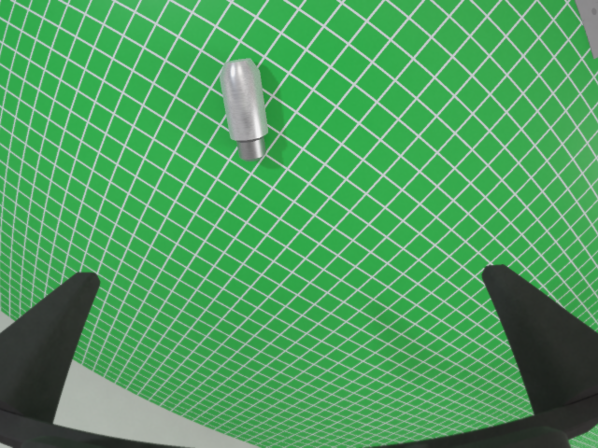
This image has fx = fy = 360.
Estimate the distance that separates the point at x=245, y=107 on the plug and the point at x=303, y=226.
0.088 metres.
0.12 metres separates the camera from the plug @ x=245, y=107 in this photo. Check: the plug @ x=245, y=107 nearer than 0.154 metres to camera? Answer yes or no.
Yes.
